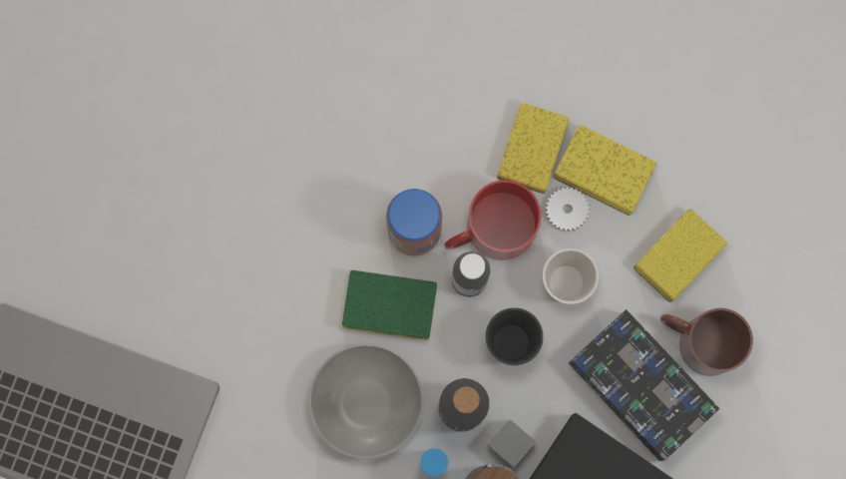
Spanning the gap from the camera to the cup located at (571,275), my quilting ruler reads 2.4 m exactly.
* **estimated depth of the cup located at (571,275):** 2.4 m.
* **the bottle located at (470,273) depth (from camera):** 2.3 m.
